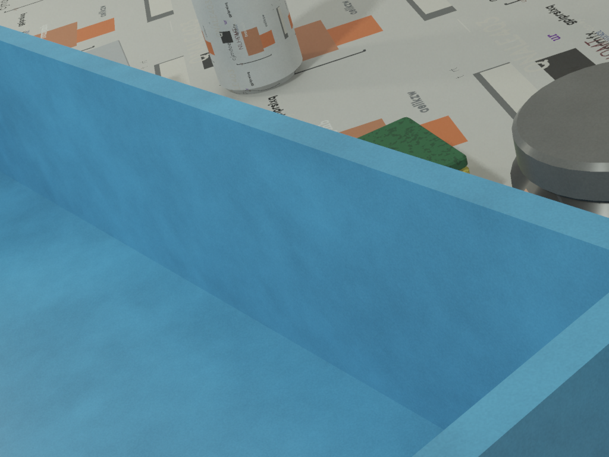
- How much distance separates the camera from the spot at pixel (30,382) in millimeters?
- 508 millimeters.
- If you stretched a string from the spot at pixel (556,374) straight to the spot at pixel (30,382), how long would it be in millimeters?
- 328 millimeters.
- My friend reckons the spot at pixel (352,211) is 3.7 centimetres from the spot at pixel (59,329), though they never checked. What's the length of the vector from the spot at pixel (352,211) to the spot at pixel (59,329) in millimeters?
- 226 millimeters.
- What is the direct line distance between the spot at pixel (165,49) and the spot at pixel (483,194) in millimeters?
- 588 millimeters.
